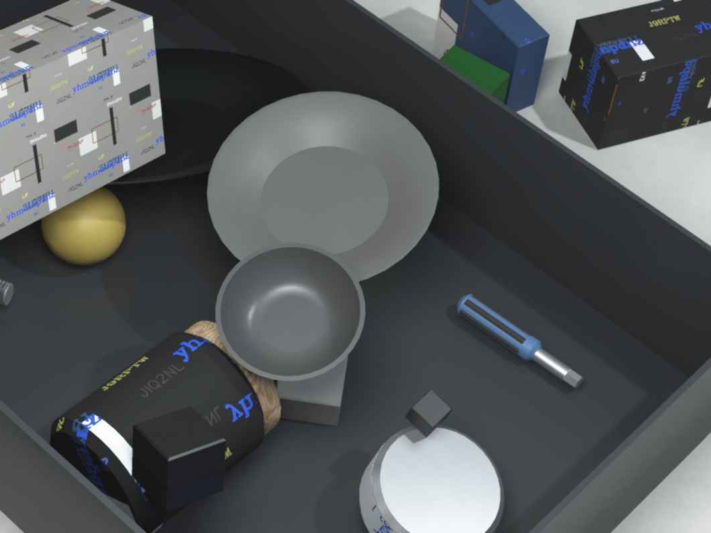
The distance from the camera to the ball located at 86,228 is 45 inches.
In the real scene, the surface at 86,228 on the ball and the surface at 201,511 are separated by 8 inches, point to point.
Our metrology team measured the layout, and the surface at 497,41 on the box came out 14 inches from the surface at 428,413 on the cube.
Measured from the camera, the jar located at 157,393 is 40 inches away.
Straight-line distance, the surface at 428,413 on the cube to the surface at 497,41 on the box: 14 inches.
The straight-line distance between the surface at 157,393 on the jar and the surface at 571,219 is 13 inches.
